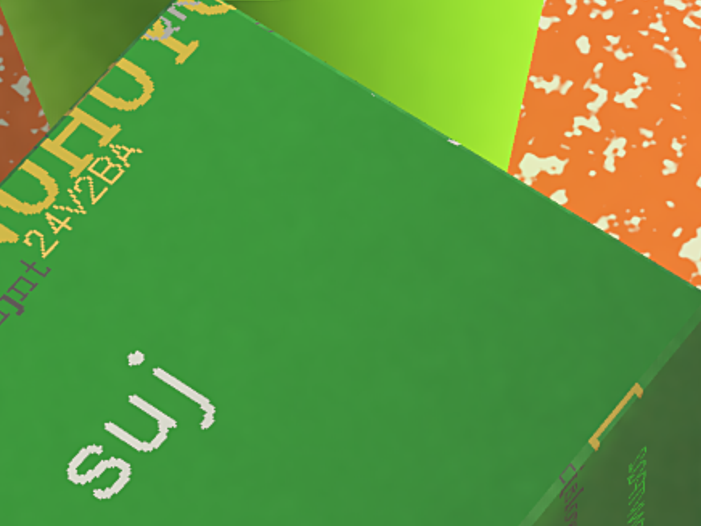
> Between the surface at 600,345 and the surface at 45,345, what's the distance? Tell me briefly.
5.5 cm or so.
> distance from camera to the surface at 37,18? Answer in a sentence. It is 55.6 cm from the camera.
The stated value is 55.6 cm.
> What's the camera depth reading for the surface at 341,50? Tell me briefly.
54.2 cm.
